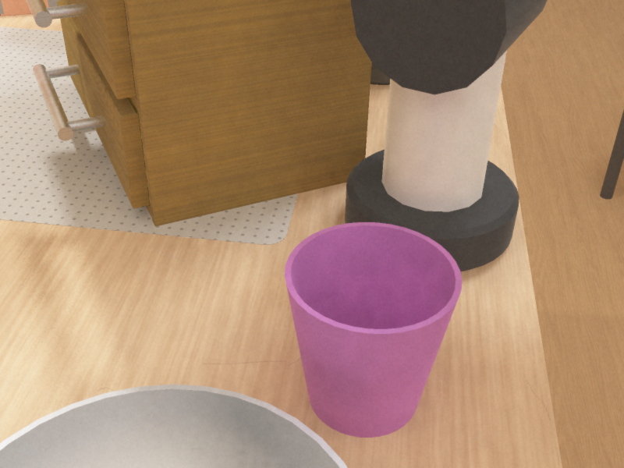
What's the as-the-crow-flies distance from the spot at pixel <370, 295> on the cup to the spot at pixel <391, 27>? 5.9 inches
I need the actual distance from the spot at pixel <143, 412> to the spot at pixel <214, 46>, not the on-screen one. 9.4 inches
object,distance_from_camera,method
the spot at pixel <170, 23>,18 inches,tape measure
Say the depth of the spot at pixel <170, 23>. 18 inches
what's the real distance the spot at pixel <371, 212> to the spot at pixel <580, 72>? 77.6 inches
